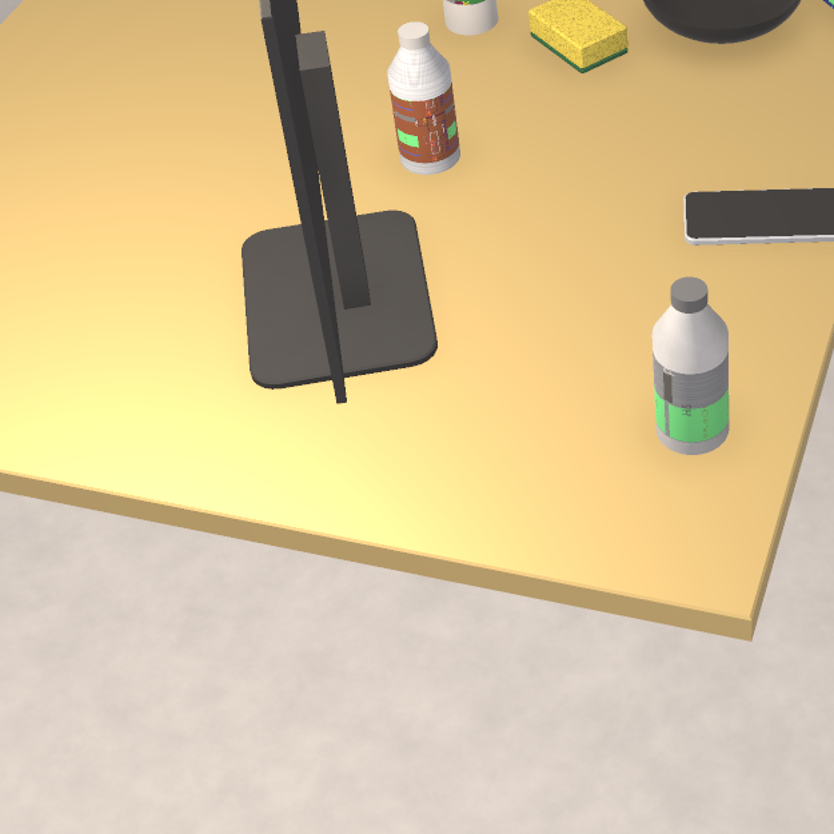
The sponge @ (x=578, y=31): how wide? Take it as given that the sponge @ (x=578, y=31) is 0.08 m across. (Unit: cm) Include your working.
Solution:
Actual size ≈ 8.0 cm (from the question)
There's nothing to calculate: the width is 8.0 cm.
